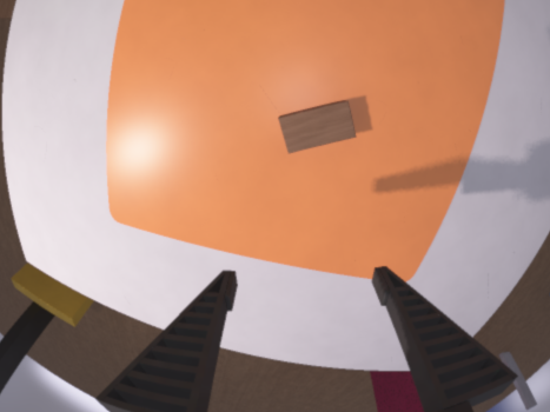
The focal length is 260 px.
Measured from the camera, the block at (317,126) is 6.7 inches away.
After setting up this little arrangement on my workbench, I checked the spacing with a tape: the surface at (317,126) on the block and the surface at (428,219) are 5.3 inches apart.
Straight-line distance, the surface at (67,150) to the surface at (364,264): 12.4 inches.
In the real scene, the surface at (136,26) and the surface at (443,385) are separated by 10.9 inches, point to point.
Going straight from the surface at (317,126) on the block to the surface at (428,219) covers 5.3 inches.
